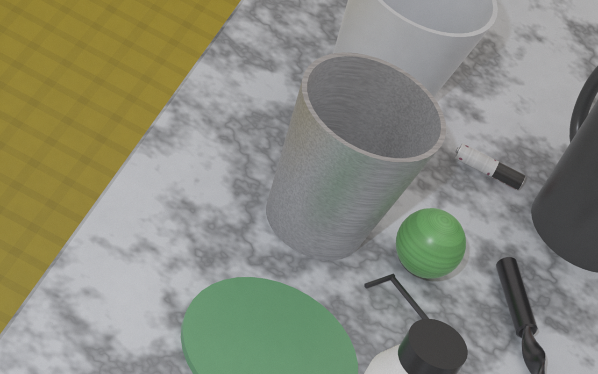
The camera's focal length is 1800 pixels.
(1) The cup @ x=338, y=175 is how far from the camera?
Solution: 0.953m
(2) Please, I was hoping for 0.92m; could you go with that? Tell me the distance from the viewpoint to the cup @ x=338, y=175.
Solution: 0.953m
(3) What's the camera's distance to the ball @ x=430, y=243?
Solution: 1m
